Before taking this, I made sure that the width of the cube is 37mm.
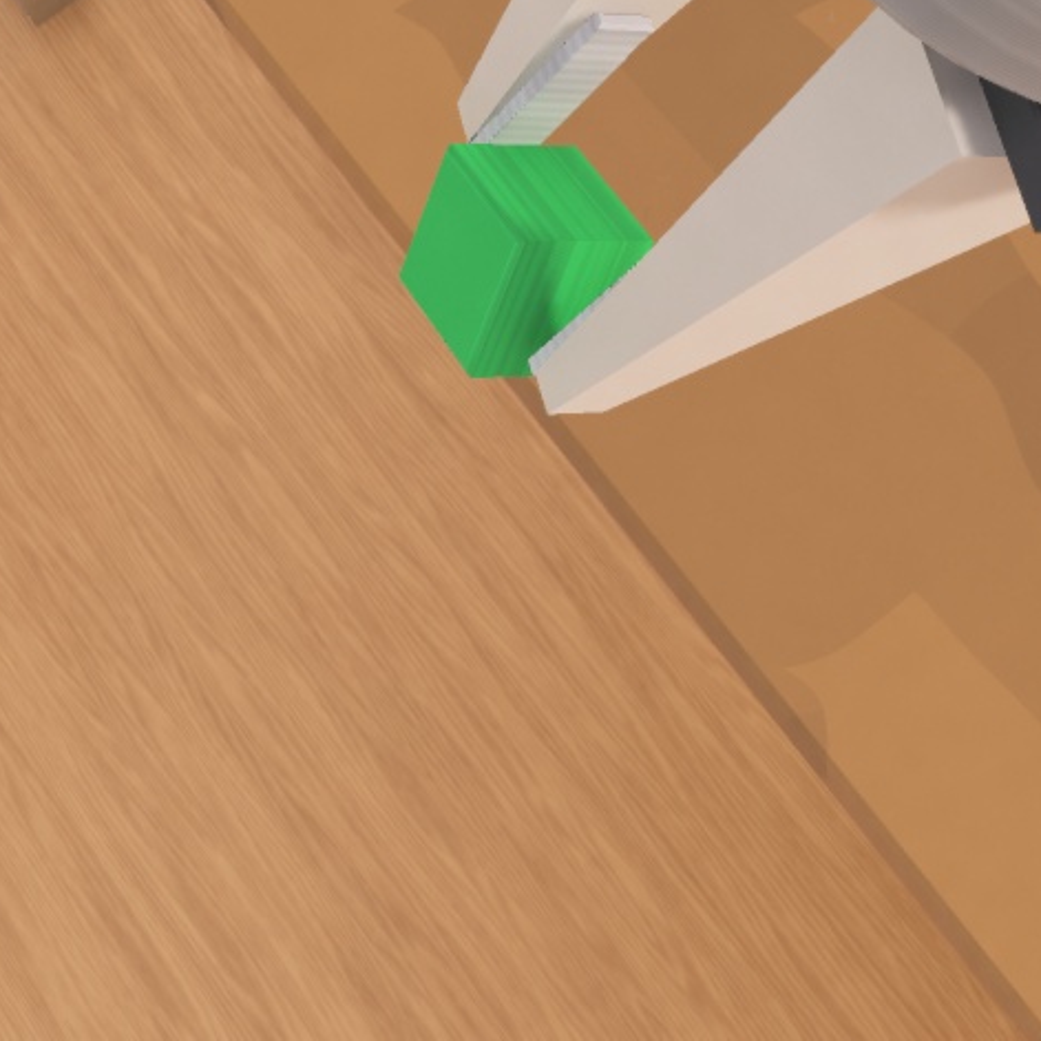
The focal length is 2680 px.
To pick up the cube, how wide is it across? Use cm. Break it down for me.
Real size ≈ 3.7 cm, as given
Answer: 3.7 cm
